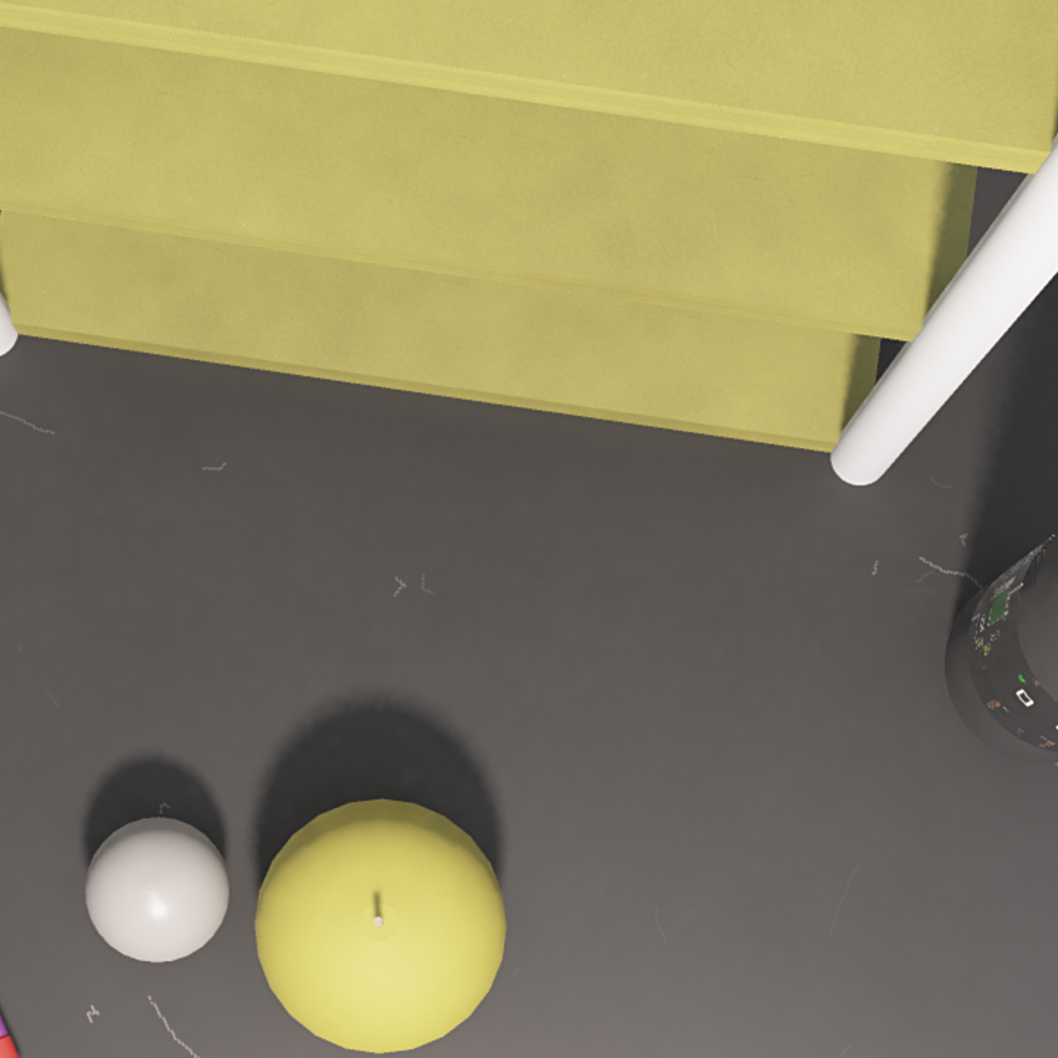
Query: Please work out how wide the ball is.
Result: roughly 4.2 cm
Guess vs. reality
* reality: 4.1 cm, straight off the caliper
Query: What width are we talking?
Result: 4.1 cm
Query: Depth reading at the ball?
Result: roughly 84.3 cm
